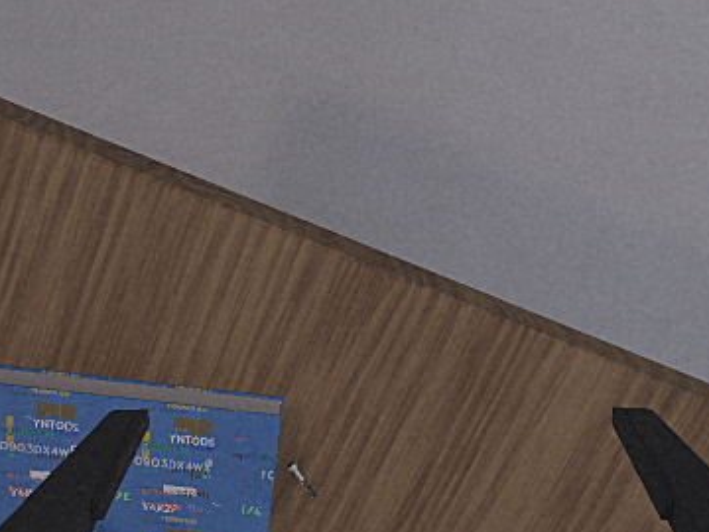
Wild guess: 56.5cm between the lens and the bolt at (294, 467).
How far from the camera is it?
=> 45.6cm
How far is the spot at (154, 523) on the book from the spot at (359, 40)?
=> 67.2cm
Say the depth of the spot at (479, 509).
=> 47.1cm
